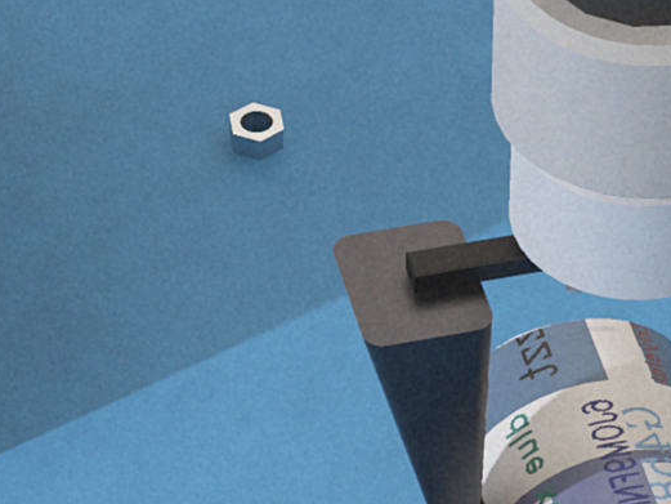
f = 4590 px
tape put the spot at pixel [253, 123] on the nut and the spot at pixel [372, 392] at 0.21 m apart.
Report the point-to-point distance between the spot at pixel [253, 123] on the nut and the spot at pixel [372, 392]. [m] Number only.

0.21

